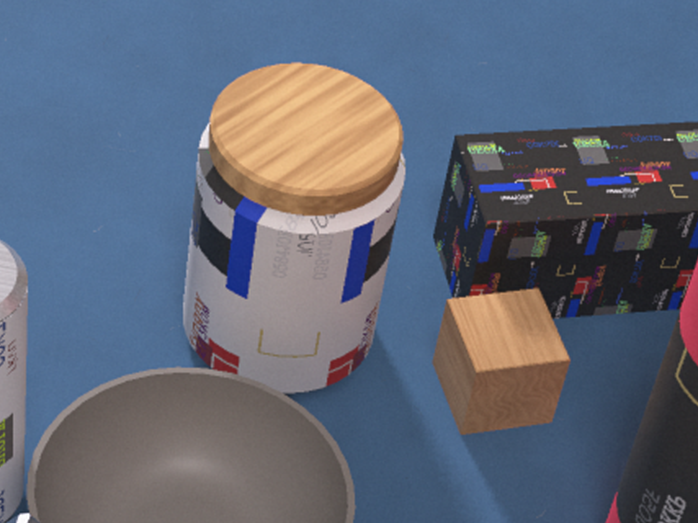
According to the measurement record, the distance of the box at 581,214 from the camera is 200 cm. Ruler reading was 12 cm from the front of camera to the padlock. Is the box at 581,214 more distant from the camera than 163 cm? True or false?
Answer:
True
